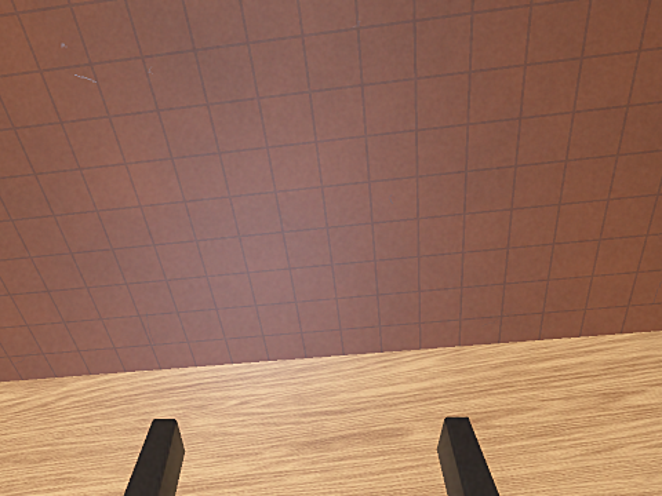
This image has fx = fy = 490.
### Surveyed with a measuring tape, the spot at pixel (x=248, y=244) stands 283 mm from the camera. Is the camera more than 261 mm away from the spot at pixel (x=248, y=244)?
yes

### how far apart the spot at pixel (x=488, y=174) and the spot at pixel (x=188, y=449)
approximately 305 mm

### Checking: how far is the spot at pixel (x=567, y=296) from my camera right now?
approximately 305 mm

